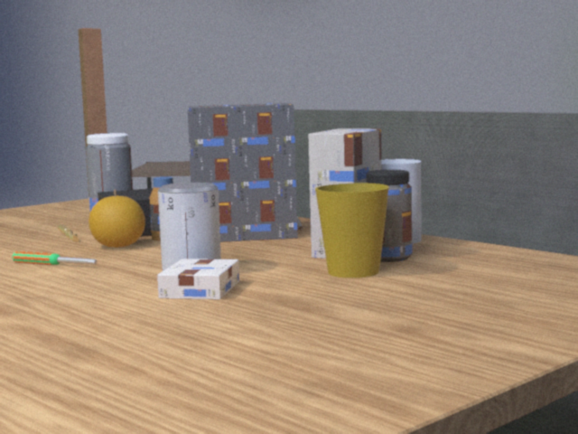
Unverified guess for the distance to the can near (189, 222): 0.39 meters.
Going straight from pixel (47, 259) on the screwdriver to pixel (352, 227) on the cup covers 0.42 meters.
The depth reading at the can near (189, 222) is 1.11 meters.
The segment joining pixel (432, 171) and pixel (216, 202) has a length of 0.69 meters.
